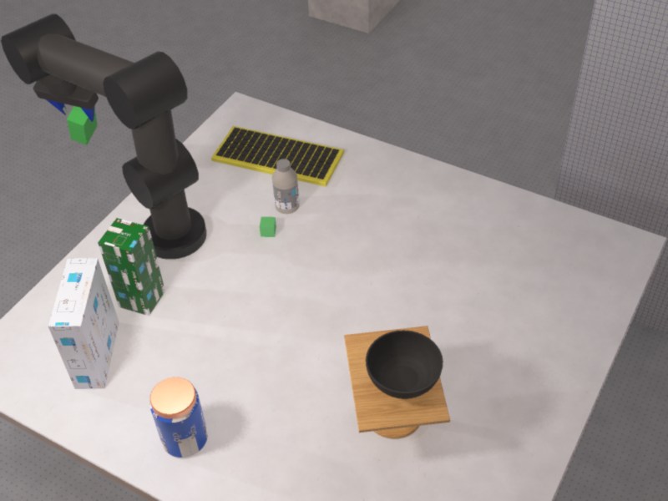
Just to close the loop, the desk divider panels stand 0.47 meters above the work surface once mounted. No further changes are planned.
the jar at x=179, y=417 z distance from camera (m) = 1.5
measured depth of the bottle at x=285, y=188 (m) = 2
